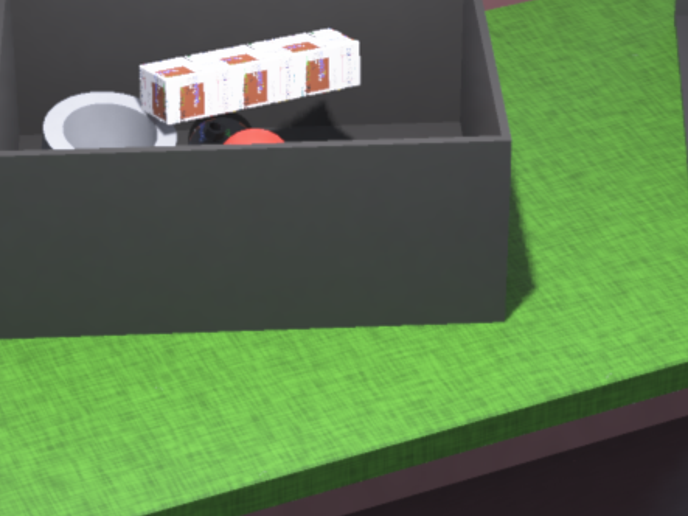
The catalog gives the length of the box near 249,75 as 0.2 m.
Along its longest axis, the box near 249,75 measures 0.2 m.
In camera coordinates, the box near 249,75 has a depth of 2.4 m.
